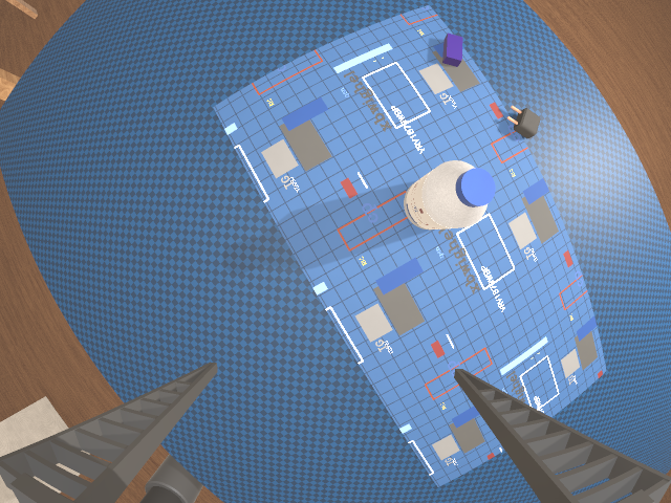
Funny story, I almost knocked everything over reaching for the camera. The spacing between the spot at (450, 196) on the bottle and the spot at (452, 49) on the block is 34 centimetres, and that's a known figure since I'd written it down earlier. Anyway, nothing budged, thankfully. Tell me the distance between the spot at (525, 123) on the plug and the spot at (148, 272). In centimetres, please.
74.2 centimetres

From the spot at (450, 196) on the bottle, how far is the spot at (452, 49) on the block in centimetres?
34 centimetres

